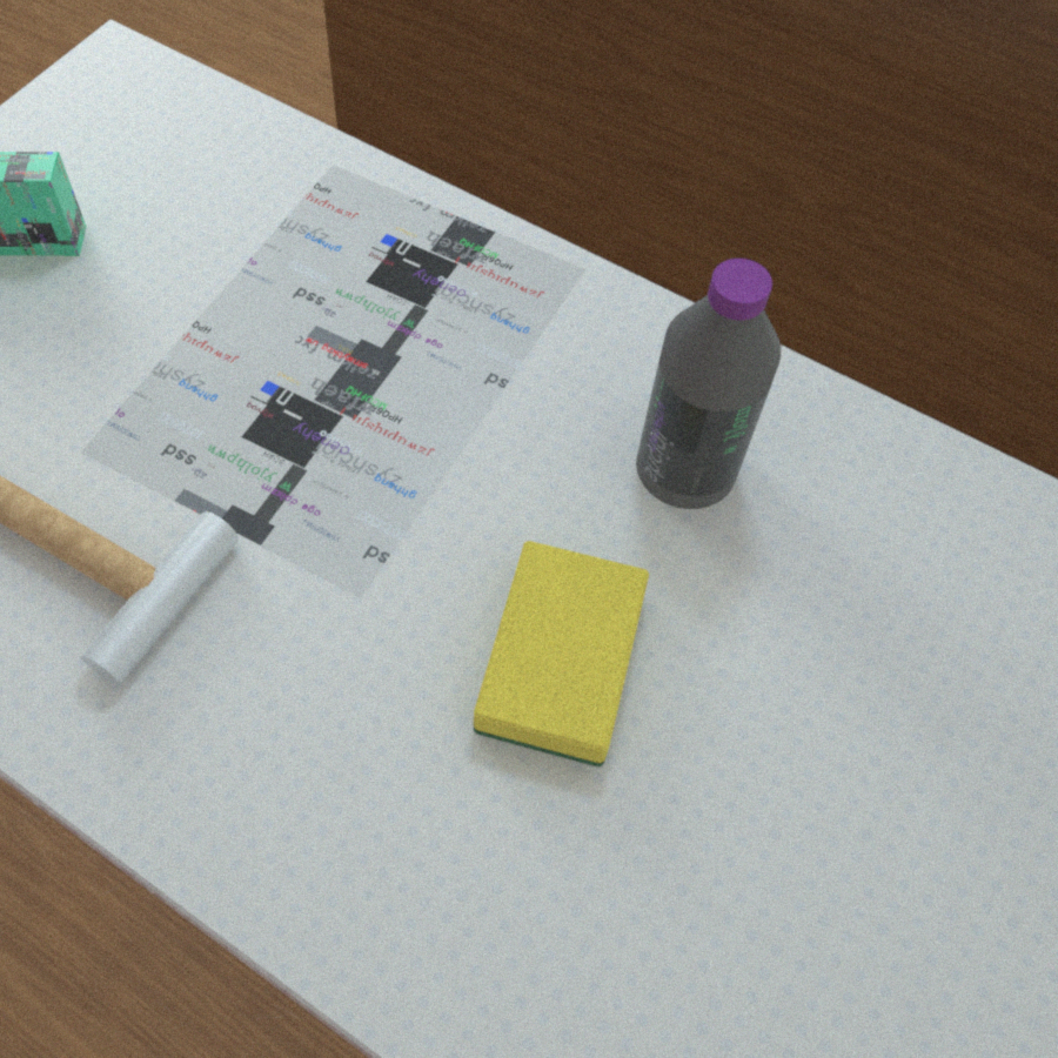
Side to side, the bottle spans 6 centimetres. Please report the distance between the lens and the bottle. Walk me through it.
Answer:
Actual size ~ 6.0 cm (your figure)
Endpoints: (657, 369), (766, 397)
Size in the image = sqrt((766 - 657)**2 + (397 - 369)**2) = 113 px
Focal length ~ 1200 px
Distance from the camera = focal length * actual size / size in the image = 1200 * 6.0 / 113 = 63.7 cm
